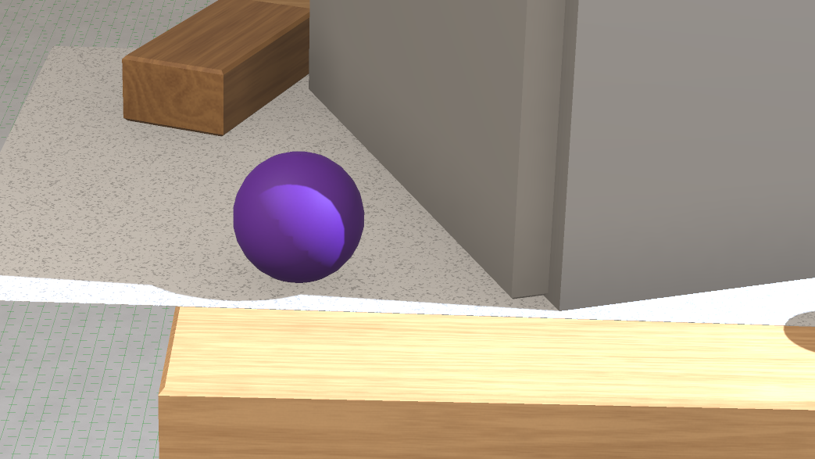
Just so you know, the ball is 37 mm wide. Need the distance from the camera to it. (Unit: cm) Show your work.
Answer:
Actual span ~ 3.7 cm, as given
Opposite edges: (233, 216), (363, 216)
Apparent span = 363 - 233 = 130 px
Focal length ~ 2230 px
Distance = focal length * actual span / apparent span = 2230 * 3.7 / 130 = 63.5 cm
